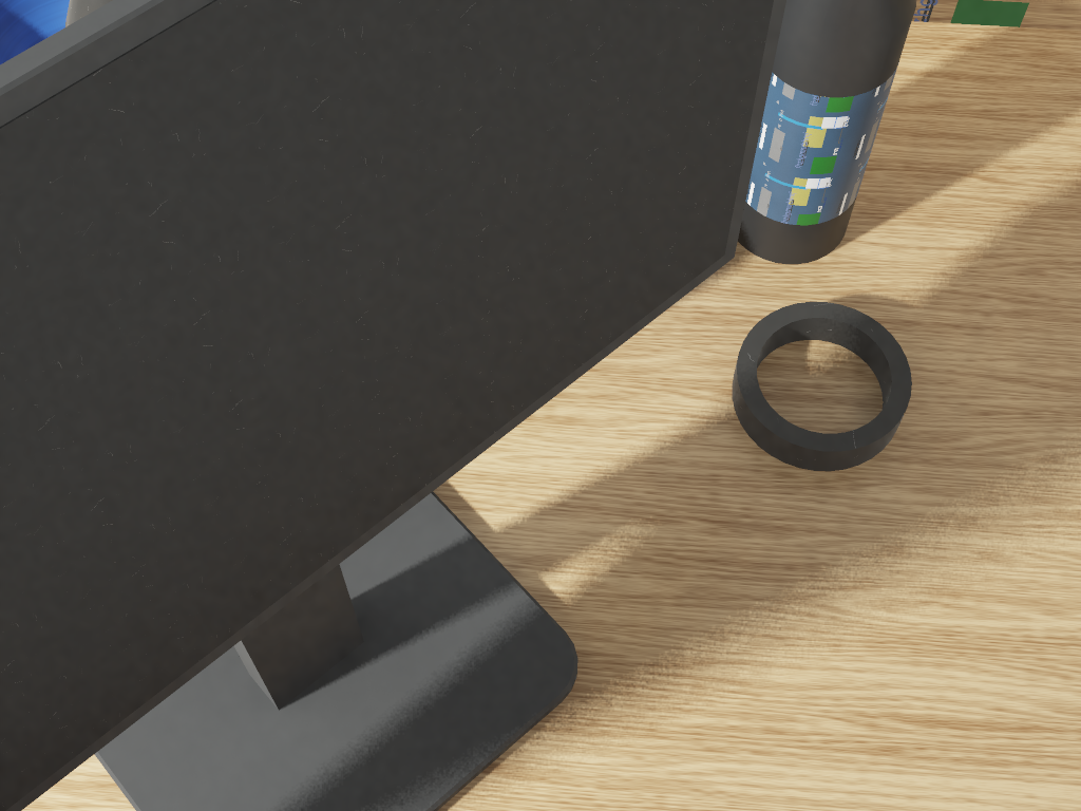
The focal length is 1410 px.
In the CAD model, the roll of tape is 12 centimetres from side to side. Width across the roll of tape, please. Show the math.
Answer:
Actual size = 12.0 cm (your figure)
There's nothing to calculate: the width is 12.0 cm.
